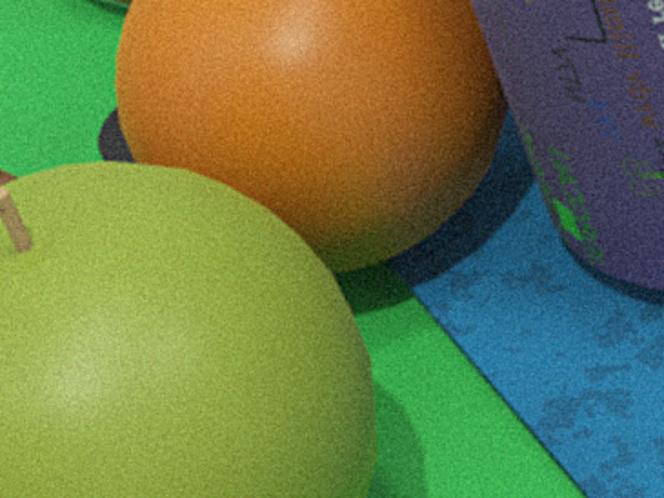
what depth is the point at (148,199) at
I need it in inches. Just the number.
23.4
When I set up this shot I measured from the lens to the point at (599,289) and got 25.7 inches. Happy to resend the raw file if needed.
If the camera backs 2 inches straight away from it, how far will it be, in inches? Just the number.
27.7
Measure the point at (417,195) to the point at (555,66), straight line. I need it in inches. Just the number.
1.6
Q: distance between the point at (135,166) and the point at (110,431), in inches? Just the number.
1.9
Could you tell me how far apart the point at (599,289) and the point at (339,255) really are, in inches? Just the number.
1.6
